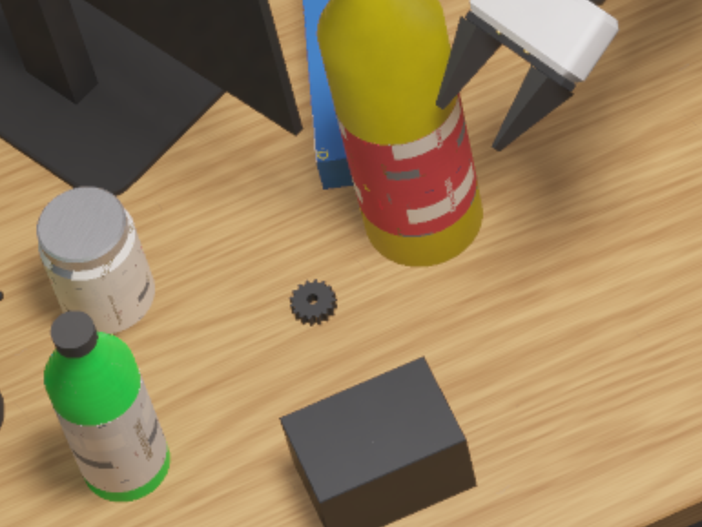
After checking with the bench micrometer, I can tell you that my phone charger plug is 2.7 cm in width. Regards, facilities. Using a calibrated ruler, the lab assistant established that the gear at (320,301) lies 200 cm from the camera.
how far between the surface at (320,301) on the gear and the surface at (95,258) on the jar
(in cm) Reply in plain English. Straight line: 14 cm.
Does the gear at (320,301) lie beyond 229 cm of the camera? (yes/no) no
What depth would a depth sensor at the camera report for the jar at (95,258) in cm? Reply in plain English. That's 195 cm.
